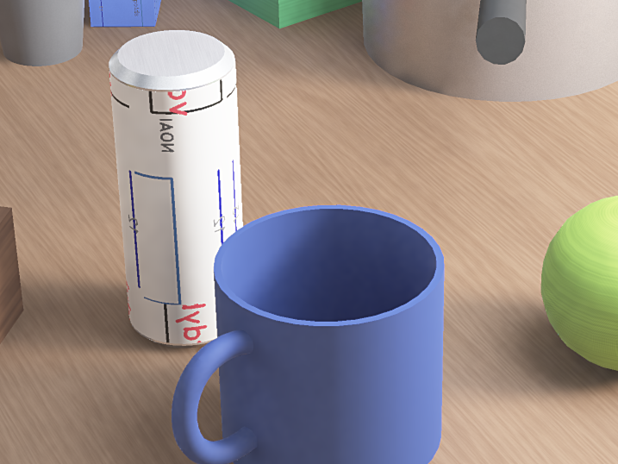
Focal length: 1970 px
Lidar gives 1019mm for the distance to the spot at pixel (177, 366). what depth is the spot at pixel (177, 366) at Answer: 1019mm
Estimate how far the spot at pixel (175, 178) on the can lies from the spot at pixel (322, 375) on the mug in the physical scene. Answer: approximately 147mm
